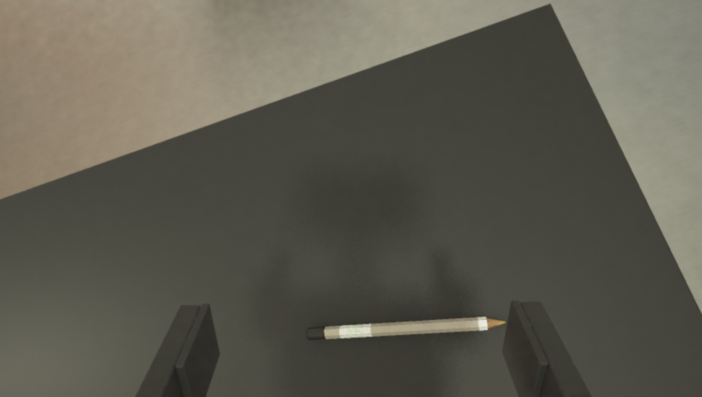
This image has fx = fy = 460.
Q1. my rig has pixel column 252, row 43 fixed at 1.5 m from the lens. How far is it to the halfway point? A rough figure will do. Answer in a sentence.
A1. That comes to 0.75 m.

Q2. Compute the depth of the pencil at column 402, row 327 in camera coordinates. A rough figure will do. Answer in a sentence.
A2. The camera is 0.31 m from the pencil at column 402, row 327.

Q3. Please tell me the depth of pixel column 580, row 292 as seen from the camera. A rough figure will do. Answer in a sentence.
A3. The camera is 0.29 m from pixel column 580, row 292.

